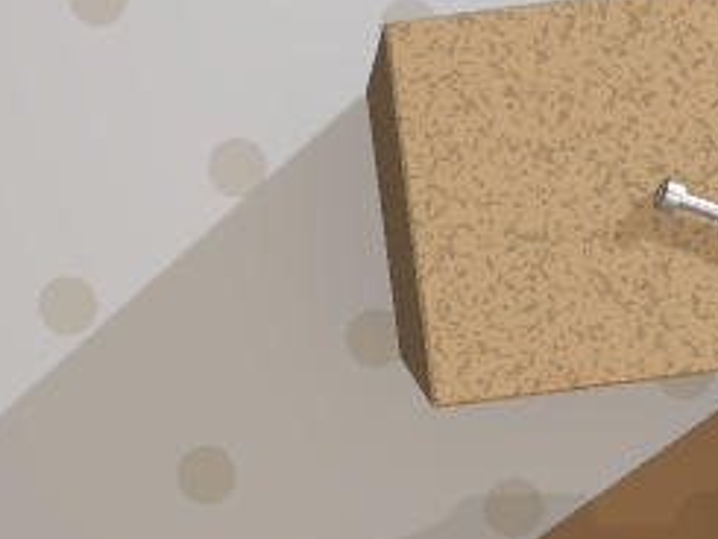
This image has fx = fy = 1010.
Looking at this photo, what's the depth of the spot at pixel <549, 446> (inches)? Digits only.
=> 10.2
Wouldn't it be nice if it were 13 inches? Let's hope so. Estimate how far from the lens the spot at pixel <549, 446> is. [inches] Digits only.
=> 10.2
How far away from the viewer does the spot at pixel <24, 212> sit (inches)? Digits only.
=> 10
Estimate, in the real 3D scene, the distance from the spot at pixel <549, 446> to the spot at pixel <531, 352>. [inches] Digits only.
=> 3.5
